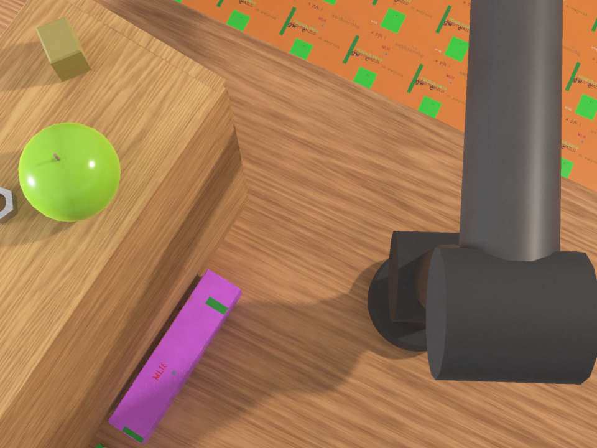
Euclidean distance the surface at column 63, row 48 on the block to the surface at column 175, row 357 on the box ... 44.2 centimeters
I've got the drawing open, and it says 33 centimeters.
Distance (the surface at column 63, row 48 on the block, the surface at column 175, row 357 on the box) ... 33 centimeters
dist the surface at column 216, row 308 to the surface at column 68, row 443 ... 16.4 centimeters
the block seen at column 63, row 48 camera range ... 51.9 centimeters
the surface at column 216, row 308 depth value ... 77.6 centimeters
